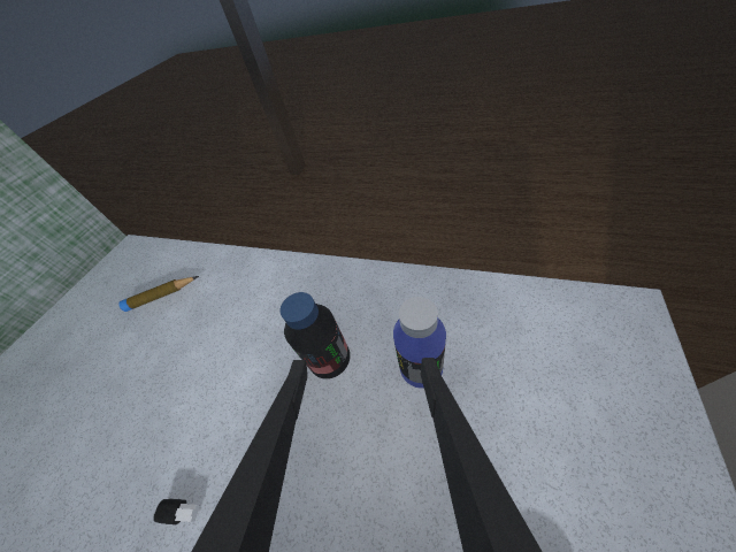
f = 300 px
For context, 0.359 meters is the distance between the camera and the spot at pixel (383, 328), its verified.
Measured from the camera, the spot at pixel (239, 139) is 2.319 meters away.
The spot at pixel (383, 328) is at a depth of 0.359 meters.
